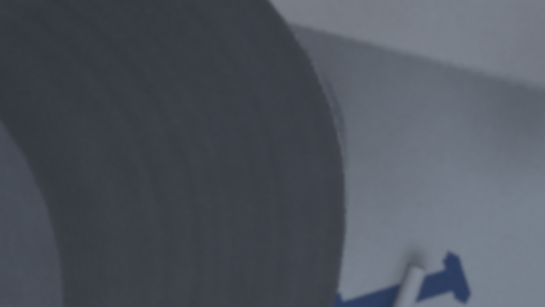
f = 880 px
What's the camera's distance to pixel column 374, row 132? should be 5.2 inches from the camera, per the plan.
roughly 6.9 inches

